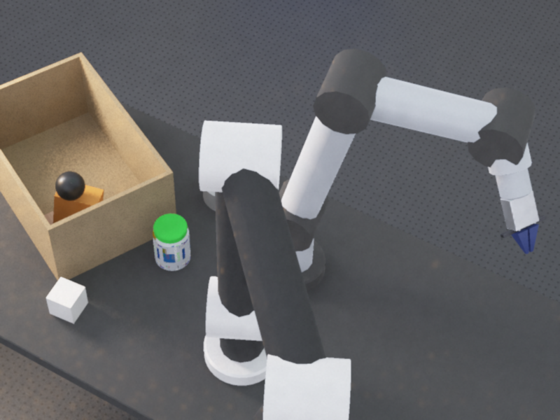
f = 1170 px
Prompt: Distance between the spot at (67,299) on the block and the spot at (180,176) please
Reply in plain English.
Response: That's roughly 0.4 m.

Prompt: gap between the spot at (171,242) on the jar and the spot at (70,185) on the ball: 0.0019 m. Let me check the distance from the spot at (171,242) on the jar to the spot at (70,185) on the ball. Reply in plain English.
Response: I think there's been a mix-up: it looks like 0.22 m, not 0.0019 m.

